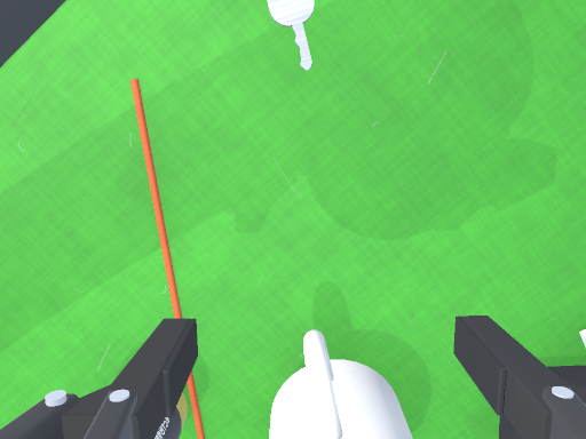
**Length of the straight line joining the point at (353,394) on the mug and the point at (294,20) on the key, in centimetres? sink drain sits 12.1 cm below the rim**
18.6

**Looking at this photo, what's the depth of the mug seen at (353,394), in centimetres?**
23.3

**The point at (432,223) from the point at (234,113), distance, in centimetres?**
12

